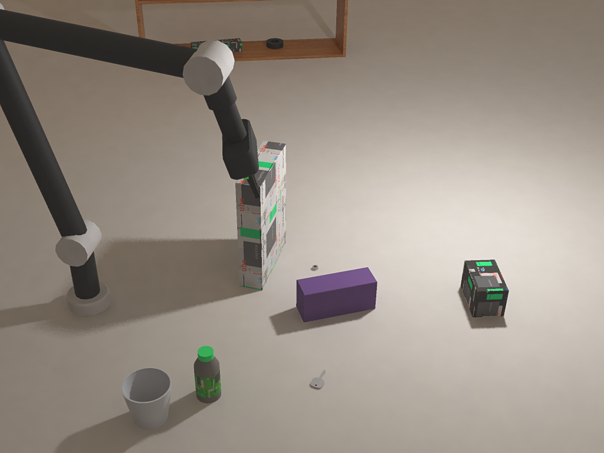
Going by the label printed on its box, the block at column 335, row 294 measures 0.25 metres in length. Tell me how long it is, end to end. 0.25 metres
